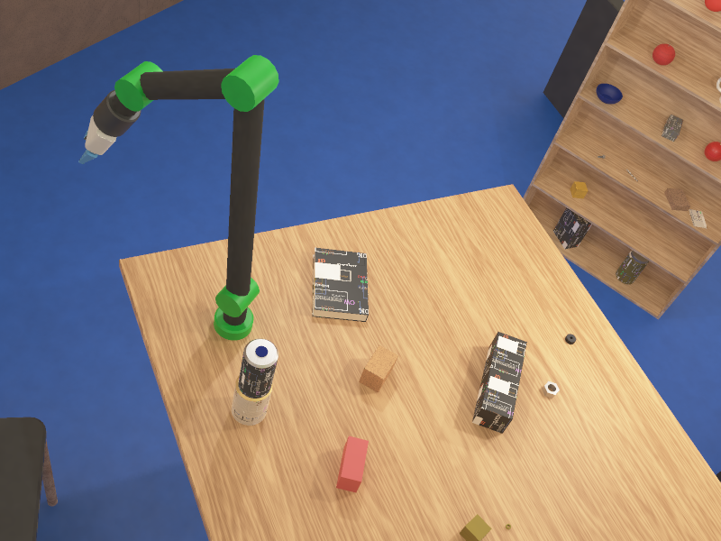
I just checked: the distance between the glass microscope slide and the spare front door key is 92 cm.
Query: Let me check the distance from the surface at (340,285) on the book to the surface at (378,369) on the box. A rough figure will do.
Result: around 26 cm
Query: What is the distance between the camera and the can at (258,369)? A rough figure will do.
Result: around 154 cm
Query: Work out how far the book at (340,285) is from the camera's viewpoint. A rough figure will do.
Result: around 195 cm
